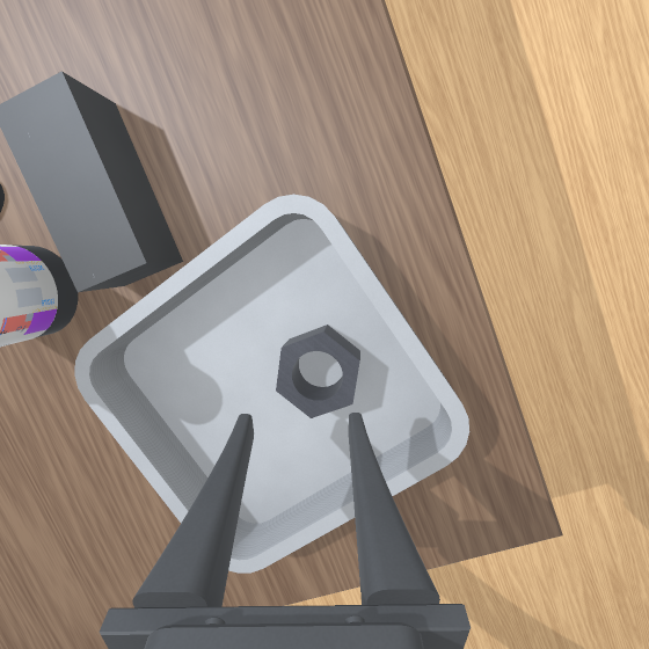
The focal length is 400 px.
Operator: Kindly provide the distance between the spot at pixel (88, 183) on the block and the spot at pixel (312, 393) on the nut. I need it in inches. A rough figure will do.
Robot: Approx. 6 inches
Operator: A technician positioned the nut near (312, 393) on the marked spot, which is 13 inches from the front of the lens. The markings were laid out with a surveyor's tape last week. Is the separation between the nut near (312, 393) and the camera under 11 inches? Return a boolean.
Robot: False
